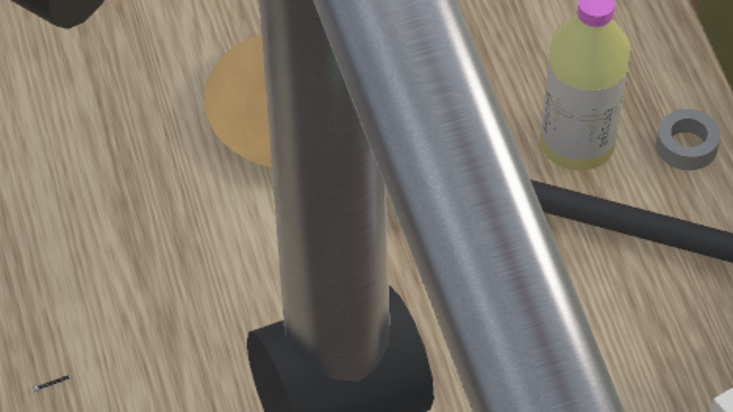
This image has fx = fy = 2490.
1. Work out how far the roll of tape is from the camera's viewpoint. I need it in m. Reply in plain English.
The range from the camera to the roll of tape is 2.15 meters.
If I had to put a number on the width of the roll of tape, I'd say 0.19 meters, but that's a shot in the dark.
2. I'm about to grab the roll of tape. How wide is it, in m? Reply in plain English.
For the roll of tape, the width is 0.05 meters.
